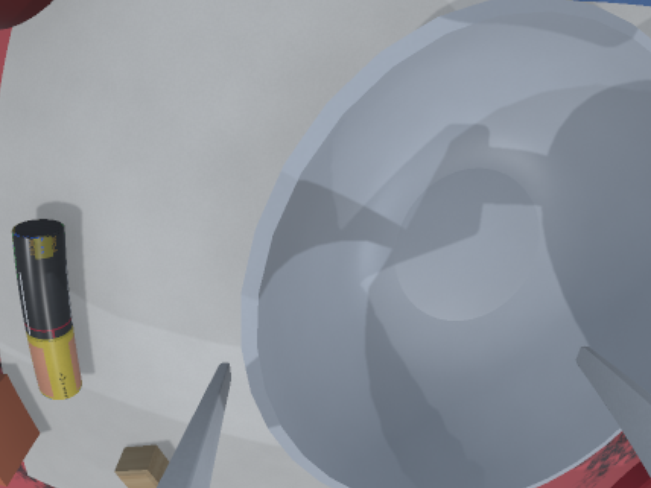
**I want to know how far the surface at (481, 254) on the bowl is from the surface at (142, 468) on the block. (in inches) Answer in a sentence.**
Taking depth into account, the surface at (481, 254) on the bowl and the surface at (142, 468) on the block are 6 in apart.

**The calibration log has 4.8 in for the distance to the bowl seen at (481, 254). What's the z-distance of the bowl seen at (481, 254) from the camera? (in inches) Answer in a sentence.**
The bowl seen at (481, 254) is at a depth of 4.8 in.

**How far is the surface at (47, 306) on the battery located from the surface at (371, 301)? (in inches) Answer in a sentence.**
A string stretched from the surface at (47, 306) on the battery to the surface at (371, 301) would measure 4.1 in.

